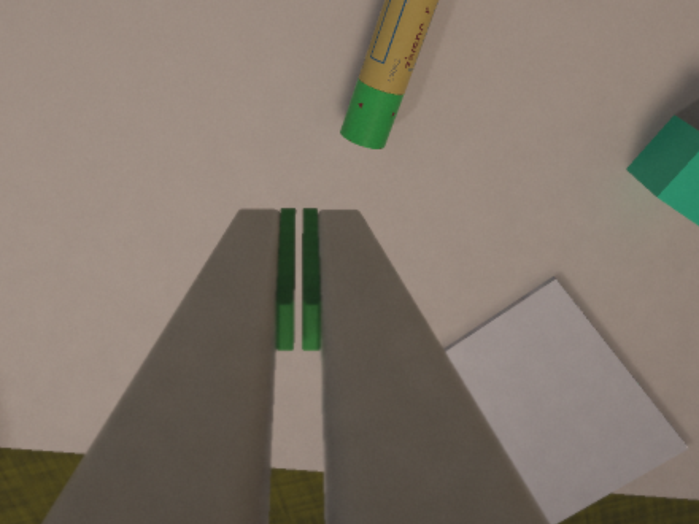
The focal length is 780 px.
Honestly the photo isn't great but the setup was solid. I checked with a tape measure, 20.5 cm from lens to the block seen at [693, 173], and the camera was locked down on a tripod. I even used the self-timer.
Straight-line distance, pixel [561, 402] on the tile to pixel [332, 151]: 11.5 cm.
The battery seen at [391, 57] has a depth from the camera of 18.9 cm.
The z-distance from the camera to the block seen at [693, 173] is 20.5 cm.
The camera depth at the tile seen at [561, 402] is 26.1 cm.
